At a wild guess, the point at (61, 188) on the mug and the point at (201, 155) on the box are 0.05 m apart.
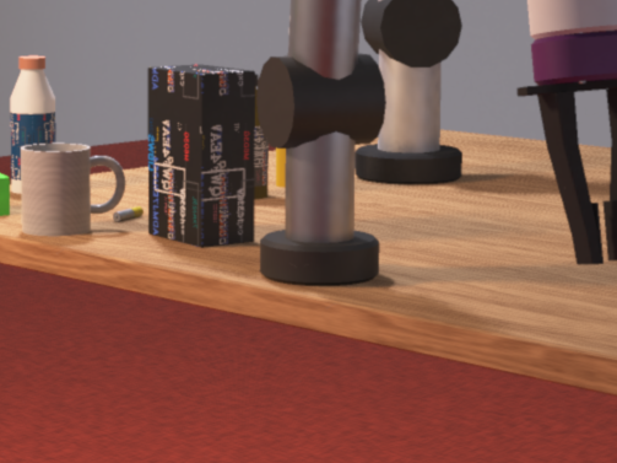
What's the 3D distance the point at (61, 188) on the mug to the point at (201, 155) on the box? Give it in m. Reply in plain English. It comes to 0.16 m.
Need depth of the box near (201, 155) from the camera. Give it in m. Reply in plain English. 1.88 m or so.
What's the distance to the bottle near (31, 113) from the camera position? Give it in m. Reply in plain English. Somewhere near 2.21 m.
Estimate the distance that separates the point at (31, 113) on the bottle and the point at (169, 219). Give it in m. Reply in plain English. Roughly 0.35 m.
